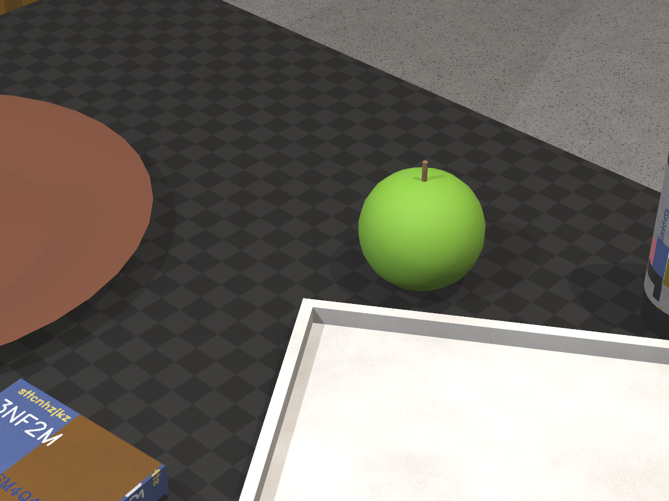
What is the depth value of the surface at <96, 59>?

approximately 80.3 cm

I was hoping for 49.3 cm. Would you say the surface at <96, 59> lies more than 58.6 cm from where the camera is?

yes

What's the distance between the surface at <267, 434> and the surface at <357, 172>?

approximately 21.9 cm

